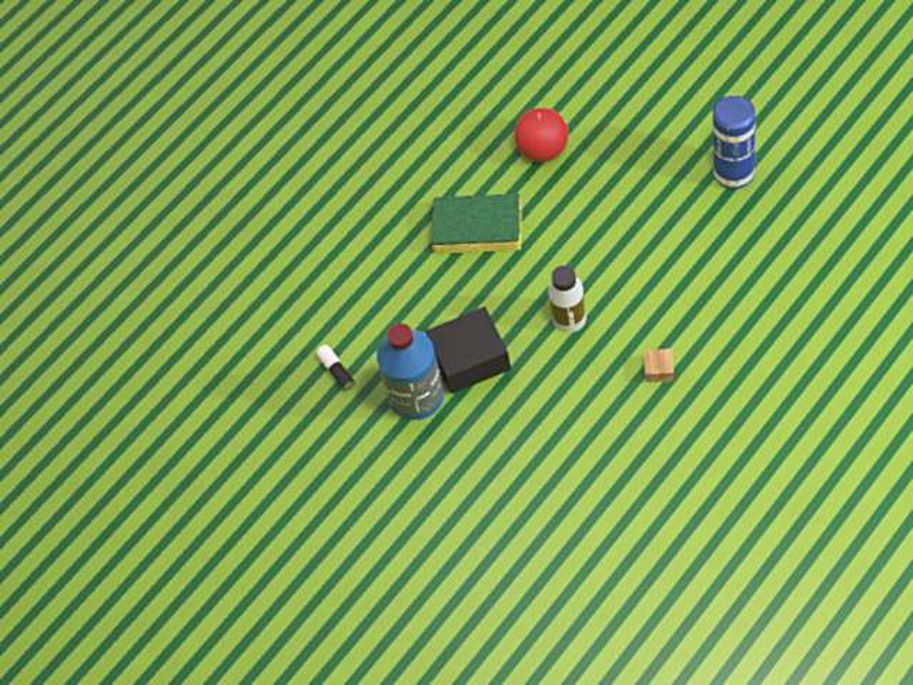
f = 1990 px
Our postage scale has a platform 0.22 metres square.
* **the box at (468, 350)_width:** 0.08 metres
